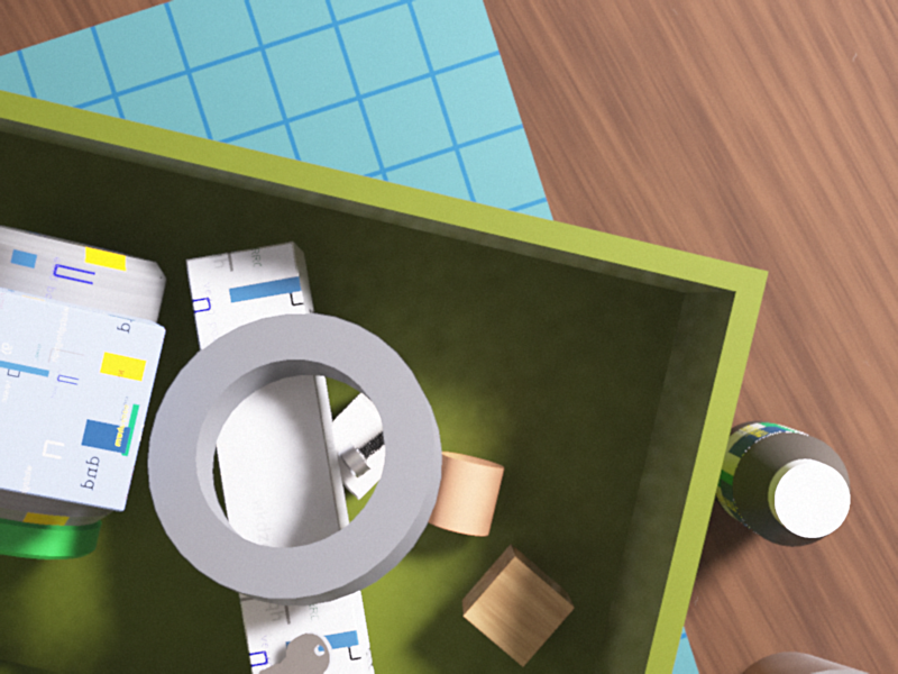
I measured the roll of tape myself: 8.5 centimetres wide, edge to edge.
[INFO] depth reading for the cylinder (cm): 48.8
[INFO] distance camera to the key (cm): 44.7
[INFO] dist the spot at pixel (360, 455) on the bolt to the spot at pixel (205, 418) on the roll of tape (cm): 5.9
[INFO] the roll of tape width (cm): 8.5
